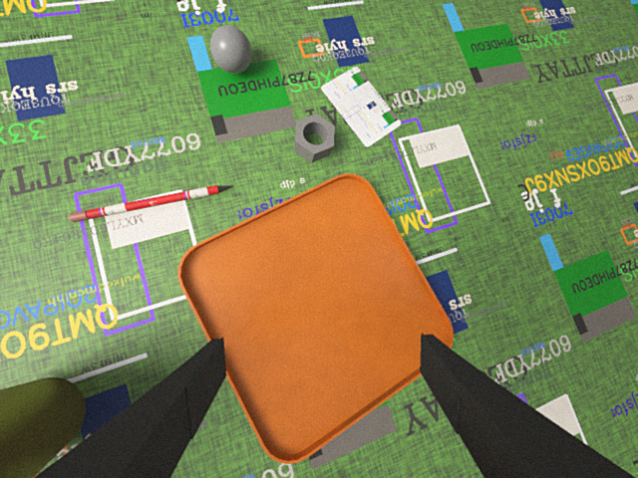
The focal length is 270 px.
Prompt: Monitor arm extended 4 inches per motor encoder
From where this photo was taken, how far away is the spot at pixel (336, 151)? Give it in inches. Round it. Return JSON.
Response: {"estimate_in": 12}

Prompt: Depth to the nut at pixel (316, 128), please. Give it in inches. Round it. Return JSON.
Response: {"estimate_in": 11}

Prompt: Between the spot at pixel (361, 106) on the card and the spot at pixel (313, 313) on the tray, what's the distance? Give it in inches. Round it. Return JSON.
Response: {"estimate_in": 9}

